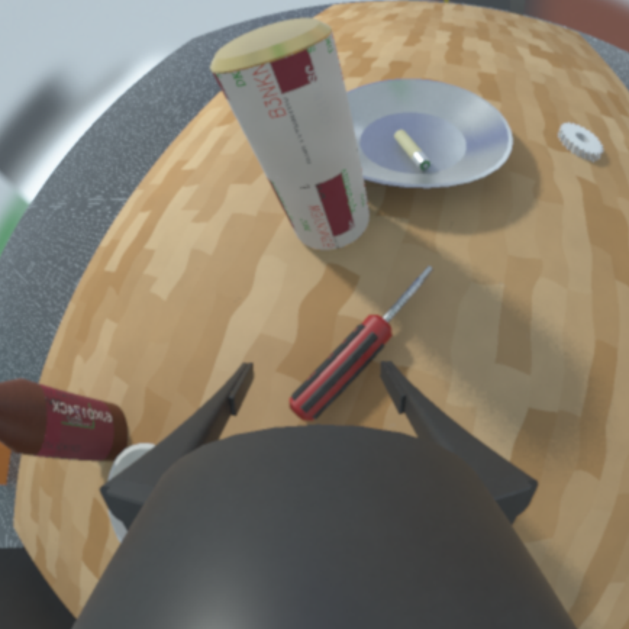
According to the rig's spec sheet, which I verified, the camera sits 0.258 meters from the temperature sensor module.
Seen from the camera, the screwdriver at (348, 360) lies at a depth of 0.148 meters.
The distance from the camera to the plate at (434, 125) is 0.216 meters.
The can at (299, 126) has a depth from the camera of 0.107 meters.
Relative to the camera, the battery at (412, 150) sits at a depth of 0.197 meters.
